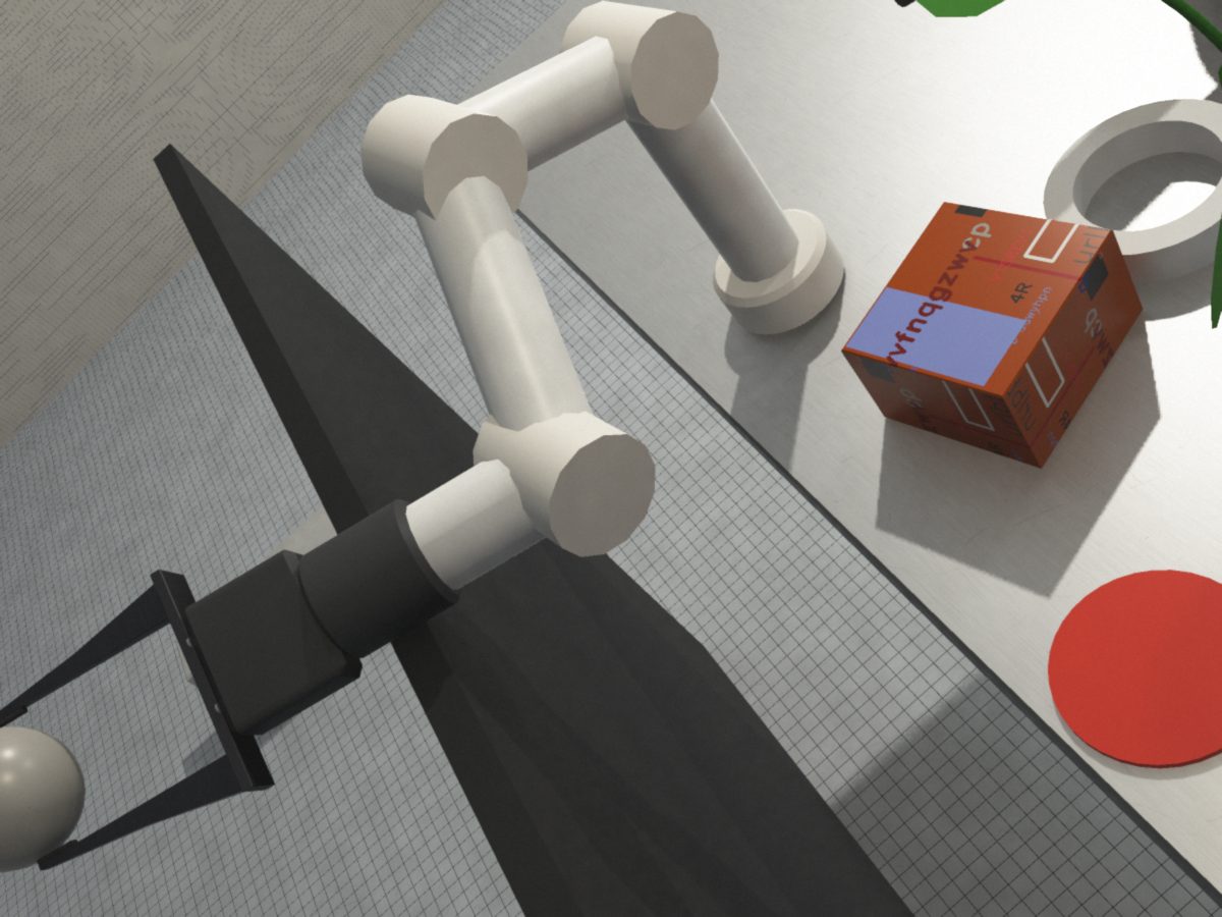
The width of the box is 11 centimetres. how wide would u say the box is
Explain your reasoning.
Actual size = 11.0 cm (given)
So the width is 11.0 cm.
